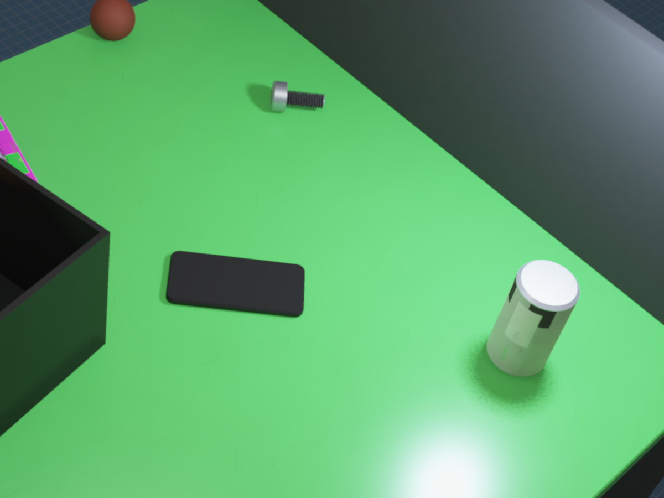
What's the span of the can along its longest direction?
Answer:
I make the can about 13.2 centimeters.
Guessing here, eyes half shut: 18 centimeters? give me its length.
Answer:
Roughly 13.2 centimeters.
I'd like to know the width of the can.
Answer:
About 6.4 centimeters across.
